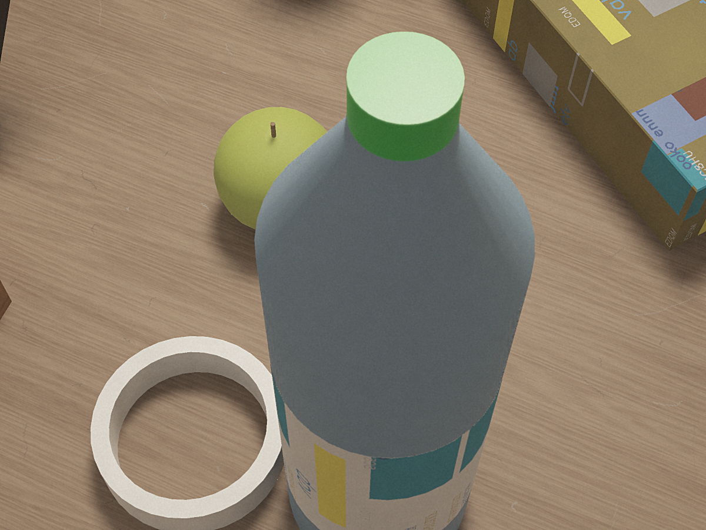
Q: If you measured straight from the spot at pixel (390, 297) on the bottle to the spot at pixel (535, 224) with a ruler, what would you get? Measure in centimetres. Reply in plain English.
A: About 32.6 cm apart.
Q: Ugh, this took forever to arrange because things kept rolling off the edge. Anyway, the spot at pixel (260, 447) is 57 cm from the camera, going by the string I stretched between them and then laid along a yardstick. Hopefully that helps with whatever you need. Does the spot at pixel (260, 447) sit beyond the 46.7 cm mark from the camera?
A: yes
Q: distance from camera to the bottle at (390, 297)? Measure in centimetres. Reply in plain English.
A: The depth is 32.5 cm.
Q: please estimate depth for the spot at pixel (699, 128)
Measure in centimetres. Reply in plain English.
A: Depth: 59.6 cm.
